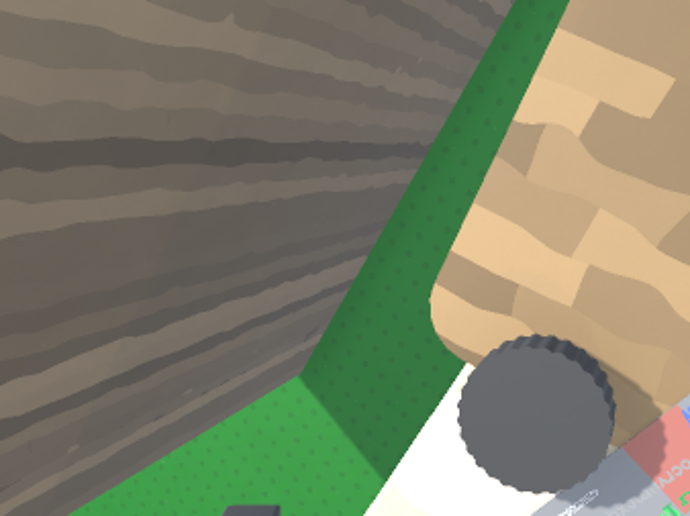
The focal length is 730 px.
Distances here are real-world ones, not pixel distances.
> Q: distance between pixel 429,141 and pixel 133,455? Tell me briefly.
I'd say 46.7 cm.
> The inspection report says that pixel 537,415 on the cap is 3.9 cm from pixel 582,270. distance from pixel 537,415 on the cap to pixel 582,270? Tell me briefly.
3.9 cm
